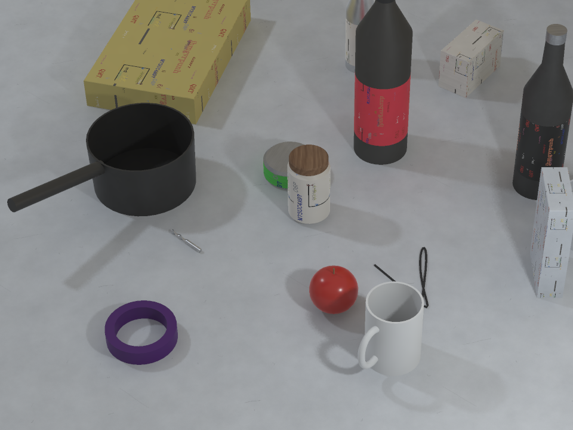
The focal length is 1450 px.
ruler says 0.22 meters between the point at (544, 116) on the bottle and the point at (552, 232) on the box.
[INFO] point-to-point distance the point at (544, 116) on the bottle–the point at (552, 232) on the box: 0.22 meters
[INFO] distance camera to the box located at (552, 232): 2.05 meters
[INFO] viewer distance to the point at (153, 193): 2.26 meters
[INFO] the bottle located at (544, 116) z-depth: 2.19 meters
